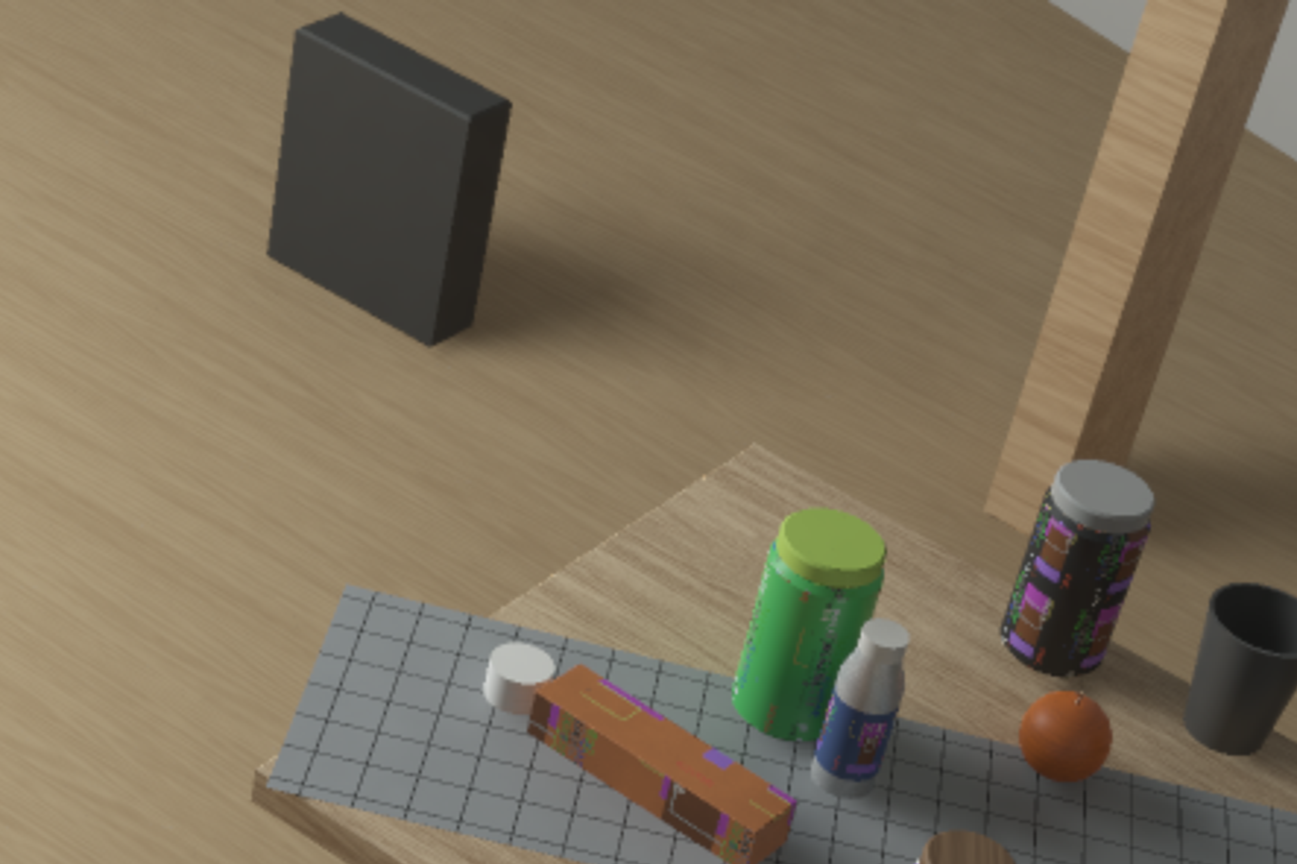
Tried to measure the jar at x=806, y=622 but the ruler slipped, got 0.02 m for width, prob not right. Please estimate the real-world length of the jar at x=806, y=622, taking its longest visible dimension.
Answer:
0.15 m.
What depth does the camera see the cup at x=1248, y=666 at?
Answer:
1.91 m.
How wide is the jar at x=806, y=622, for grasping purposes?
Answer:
0.07 m.
